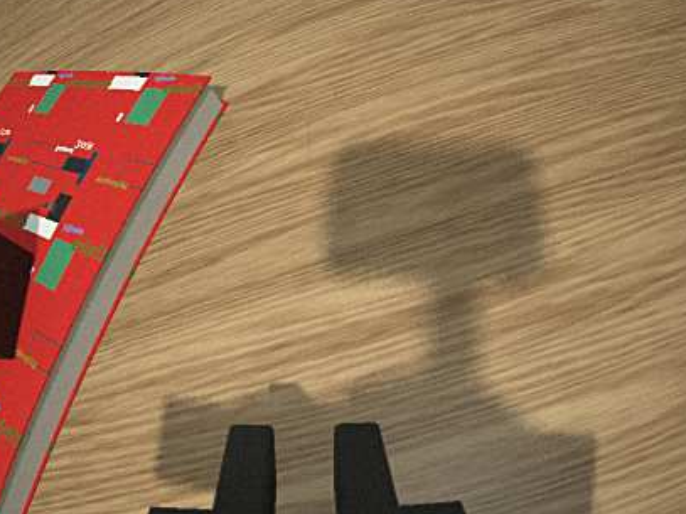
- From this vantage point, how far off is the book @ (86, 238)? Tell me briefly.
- Roughly 165 mm from the viewpoint.
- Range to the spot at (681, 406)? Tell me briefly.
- Approximately 113 mm.
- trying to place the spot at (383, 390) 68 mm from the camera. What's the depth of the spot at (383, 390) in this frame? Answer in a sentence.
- Its depth is about 136 mm.
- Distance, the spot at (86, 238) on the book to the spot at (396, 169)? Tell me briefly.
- Around 107 mm, point to point.
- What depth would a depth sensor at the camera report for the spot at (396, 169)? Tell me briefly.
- Approximately 164 mm.
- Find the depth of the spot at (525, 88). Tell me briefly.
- Estimated at 165 mm.
